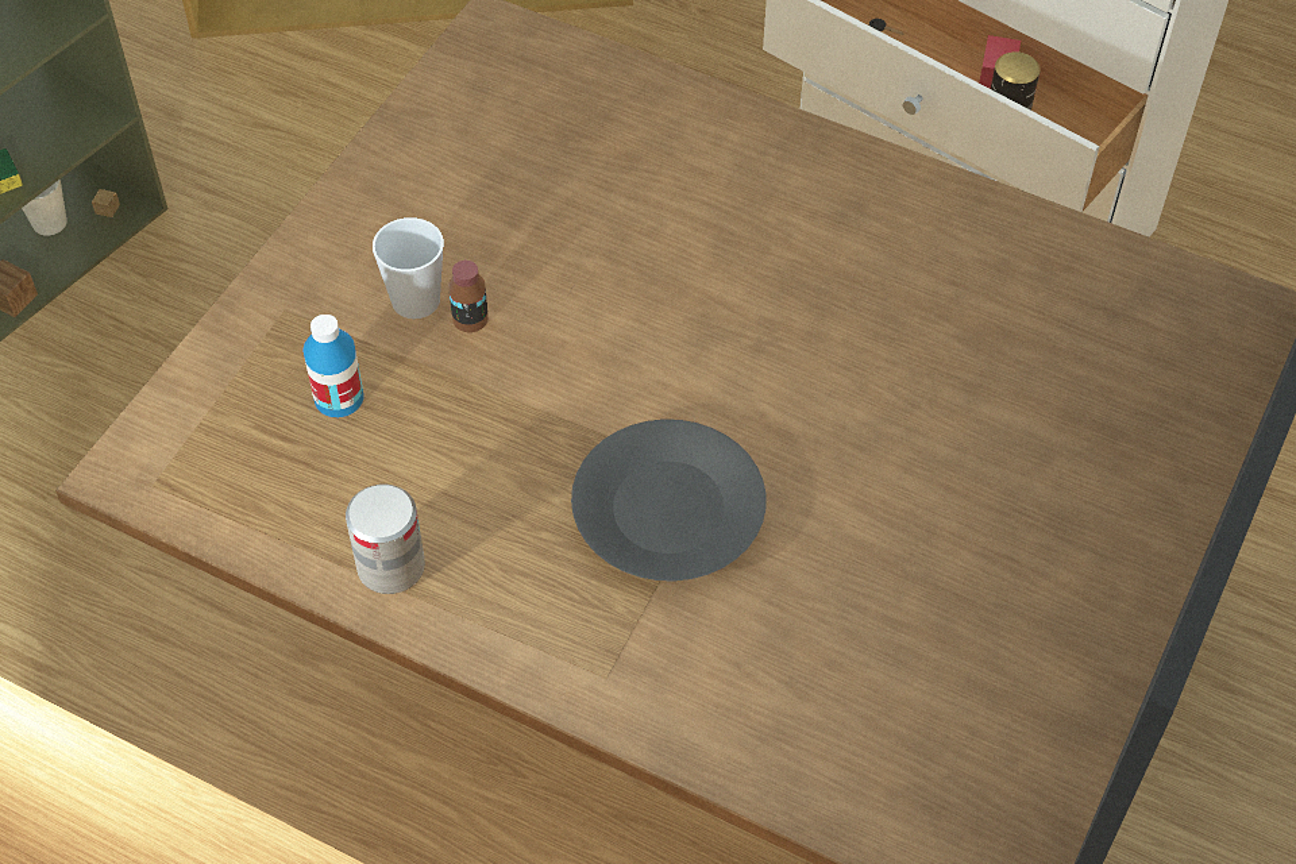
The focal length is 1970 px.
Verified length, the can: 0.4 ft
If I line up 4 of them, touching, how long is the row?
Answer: 1.6 ft
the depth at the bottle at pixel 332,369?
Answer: 7.2 ft
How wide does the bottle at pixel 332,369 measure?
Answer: 0.2 ft
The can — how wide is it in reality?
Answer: 0.2 ft
